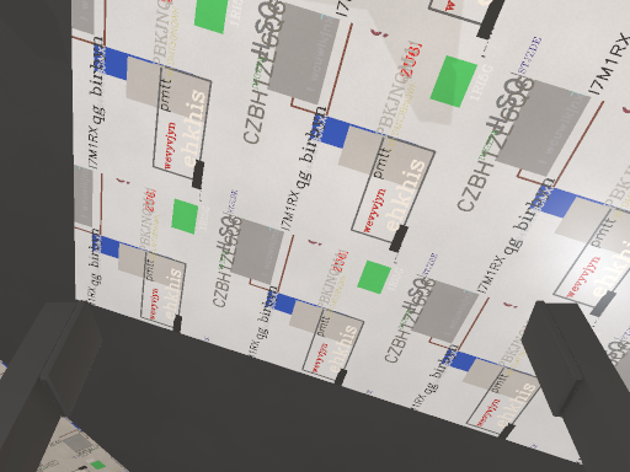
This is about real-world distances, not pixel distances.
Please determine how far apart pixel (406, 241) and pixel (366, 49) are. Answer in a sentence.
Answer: It's about 72 mm.
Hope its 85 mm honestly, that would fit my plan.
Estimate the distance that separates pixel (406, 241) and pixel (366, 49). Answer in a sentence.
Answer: I get 72 mm.
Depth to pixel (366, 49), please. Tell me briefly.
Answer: About 157 mm from the camera.
